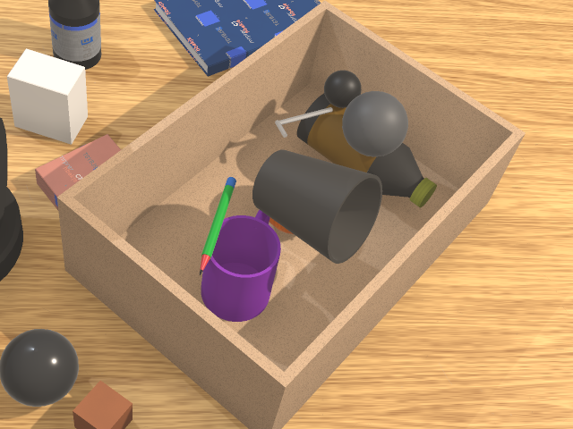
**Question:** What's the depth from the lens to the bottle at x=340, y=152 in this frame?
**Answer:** 961 mm

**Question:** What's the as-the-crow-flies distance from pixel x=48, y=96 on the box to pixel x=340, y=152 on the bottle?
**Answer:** 306 mm

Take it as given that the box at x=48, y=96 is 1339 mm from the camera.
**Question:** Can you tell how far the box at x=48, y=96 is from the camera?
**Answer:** 1339 mm

